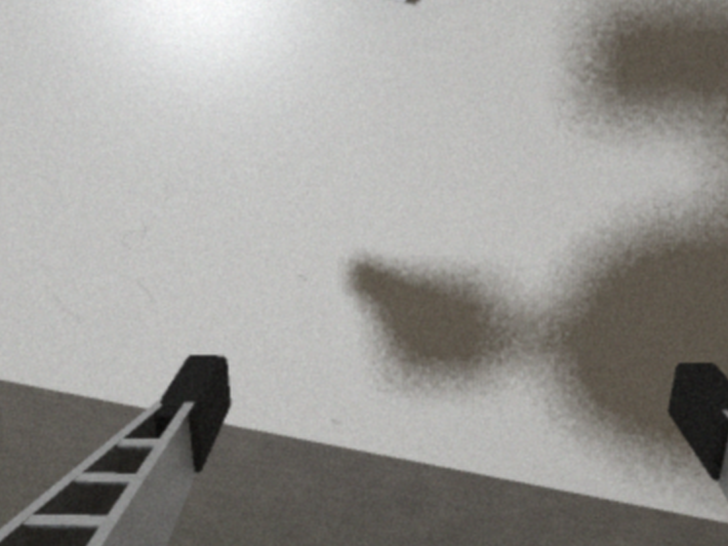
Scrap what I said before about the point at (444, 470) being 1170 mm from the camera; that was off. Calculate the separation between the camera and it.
roughly 989 mm
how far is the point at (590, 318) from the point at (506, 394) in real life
roughly 40 mm
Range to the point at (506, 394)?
roughly 228 mm
